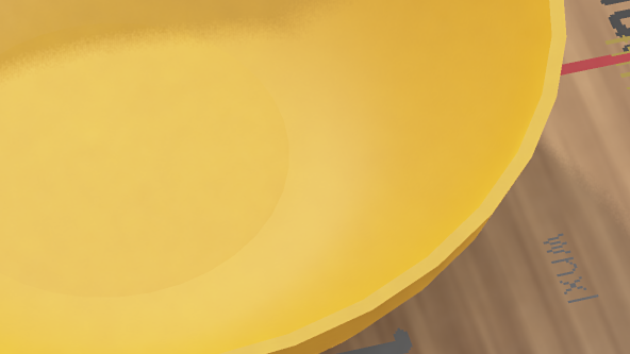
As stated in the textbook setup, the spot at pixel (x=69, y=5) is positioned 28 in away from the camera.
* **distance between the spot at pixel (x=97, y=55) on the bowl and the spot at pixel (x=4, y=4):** 1 in.
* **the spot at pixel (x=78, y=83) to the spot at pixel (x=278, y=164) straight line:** 2 in.
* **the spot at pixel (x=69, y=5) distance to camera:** 28 in.
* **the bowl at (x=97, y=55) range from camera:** 28 in.
